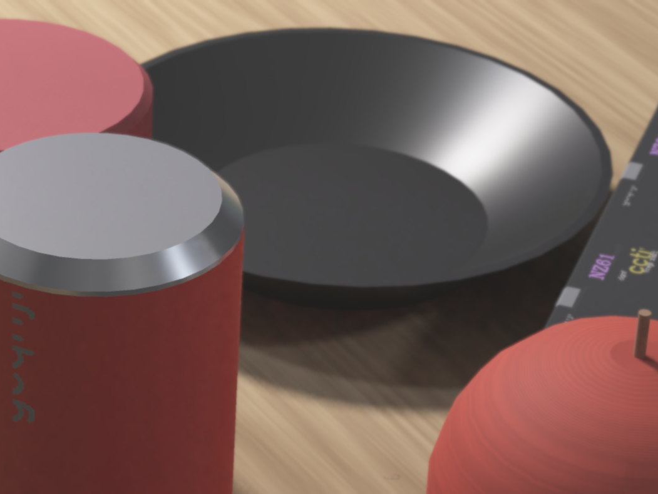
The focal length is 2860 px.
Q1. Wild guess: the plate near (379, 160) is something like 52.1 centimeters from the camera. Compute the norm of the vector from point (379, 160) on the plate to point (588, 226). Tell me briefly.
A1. 6.2 centimeters or so.

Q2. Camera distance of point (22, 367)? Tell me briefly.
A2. It's 49.4 centimeters away.

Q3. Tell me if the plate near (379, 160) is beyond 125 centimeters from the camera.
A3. no

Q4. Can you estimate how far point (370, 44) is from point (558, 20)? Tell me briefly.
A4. The distance is about 9.3 centimeters.

